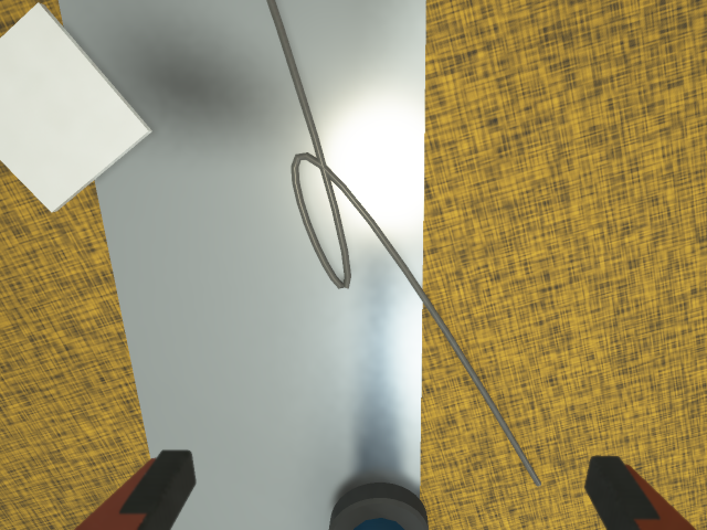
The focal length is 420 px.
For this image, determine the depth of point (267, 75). 0.29 metres.
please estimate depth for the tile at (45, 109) 0.302 metres.
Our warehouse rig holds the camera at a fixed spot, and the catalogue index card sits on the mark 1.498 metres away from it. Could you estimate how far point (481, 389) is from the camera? 0.339 metres.
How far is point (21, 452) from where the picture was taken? 0.389 metres.
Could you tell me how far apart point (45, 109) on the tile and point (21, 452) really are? 0.286 metres.
